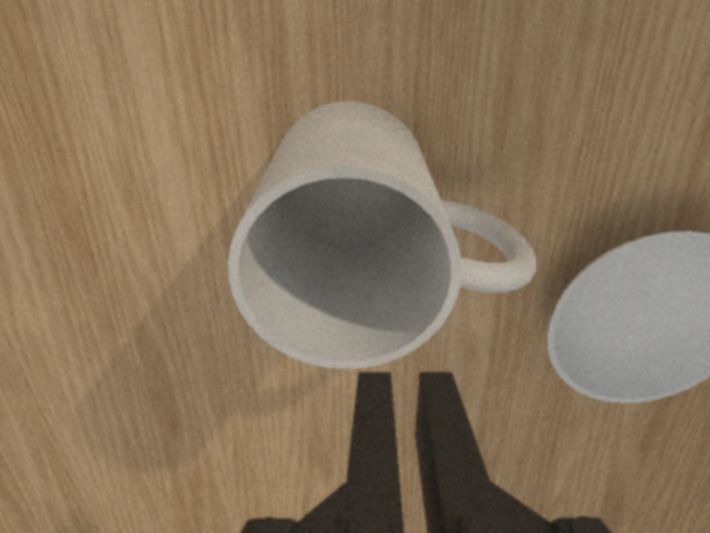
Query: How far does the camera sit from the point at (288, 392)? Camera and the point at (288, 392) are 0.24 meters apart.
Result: According to the information above, 0.24 meters.
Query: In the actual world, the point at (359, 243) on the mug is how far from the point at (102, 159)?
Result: Straight line: 0.101 meters.
